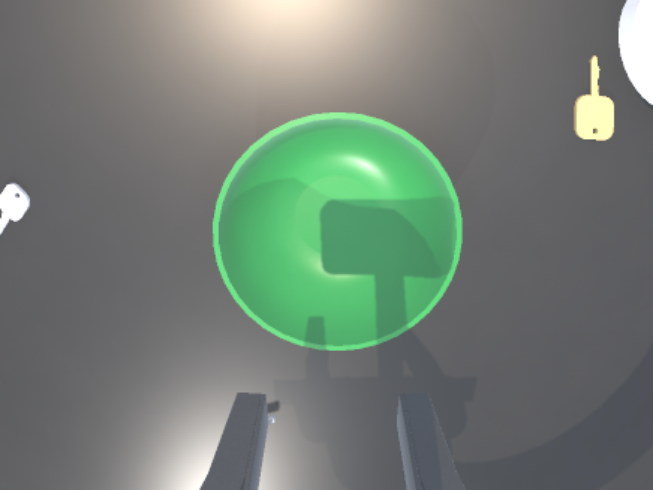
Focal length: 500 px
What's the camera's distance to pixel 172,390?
about 33.2 centimetres
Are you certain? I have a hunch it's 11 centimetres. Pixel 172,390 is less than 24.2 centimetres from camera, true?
no
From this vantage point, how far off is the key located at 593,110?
about 26.5 centimetres
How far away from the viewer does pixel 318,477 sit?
about 35.7 centimetres
